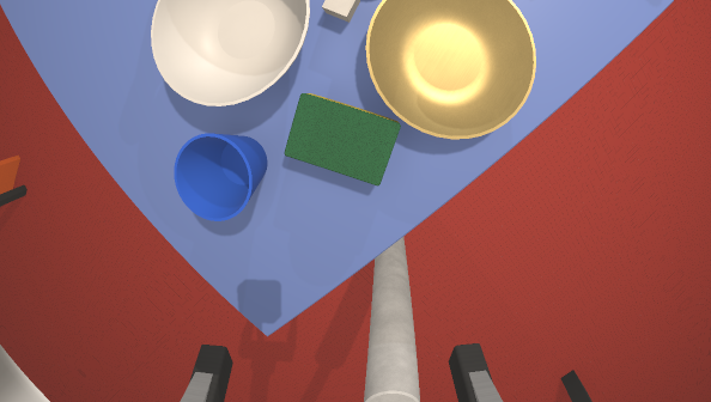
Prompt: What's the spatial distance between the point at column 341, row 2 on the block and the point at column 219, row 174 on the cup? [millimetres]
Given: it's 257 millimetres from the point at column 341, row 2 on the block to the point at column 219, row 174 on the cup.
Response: The Euclidean distance from the point at column 341, row 2 on the block to the point at column 219, row 174 on the cup measures 257 mm.

